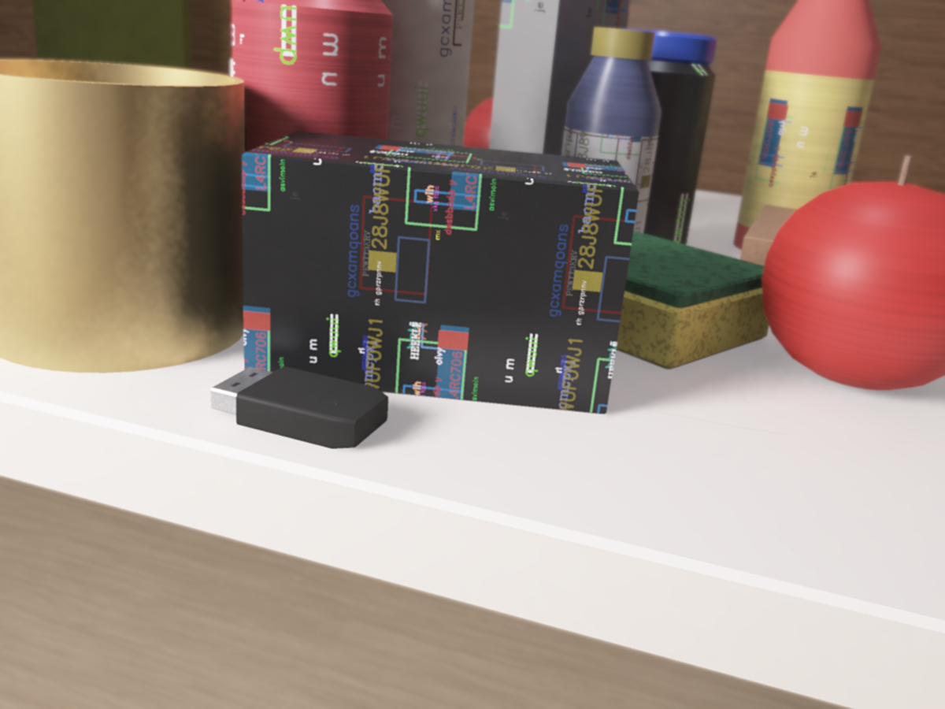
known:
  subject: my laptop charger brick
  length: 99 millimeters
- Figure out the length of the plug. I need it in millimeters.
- 52 millimeters
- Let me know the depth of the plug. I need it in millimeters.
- 250 millimeters
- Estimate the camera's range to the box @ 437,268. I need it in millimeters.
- 274 millimeters
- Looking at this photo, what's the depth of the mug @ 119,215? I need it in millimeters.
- 271 millimeters
